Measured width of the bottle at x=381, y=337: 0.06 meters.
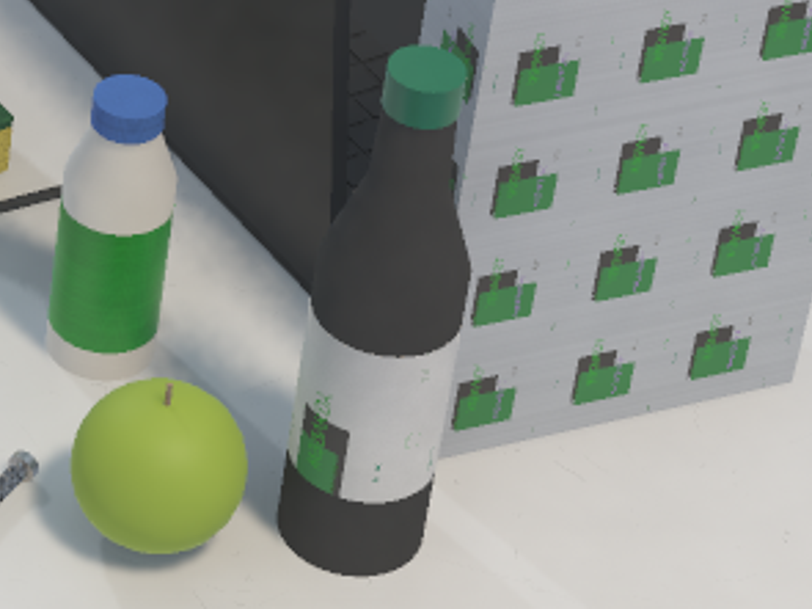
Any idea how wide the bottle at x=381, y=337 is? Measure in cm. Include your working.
Real size = 6.0 cm (your figure)
No estimate is needed, so the answer is 6.0 cm.
